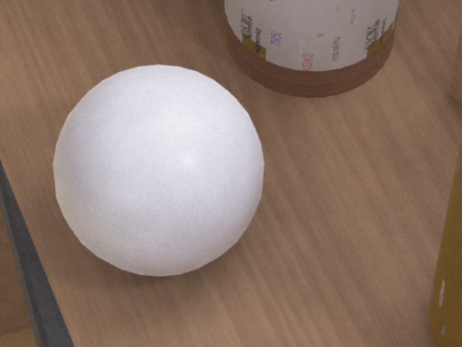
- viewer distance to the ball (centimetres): 57.6
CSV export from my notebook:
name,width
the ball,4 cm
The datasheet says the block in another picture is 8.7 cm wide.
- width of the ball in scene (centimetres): 4
